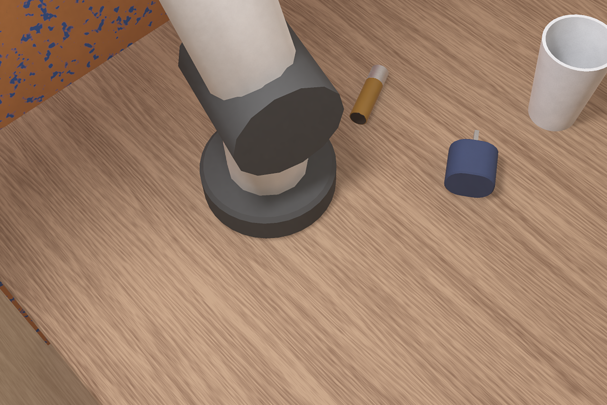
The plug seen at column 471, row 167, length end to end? Looks like 63 mm.
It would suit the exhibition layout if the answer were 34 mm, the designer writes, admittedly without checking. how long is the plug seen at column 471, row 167 Around 63 mm, longest side.
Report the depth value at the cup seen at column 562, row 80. 685 mm.
